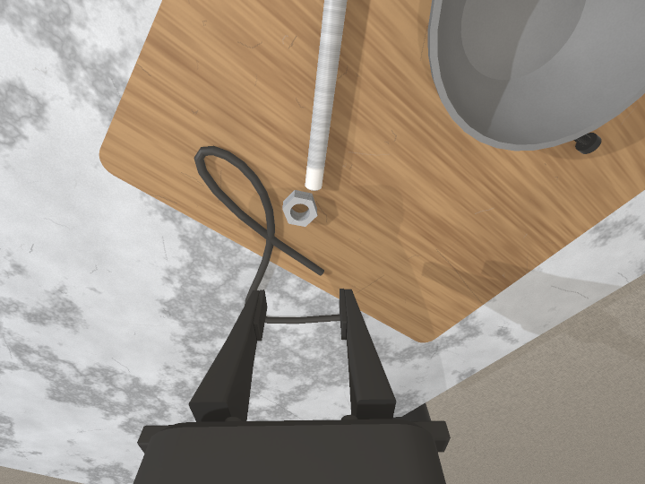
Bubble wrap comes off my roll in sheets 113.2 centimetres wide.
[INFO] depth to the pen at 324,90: 16.8 centimetres
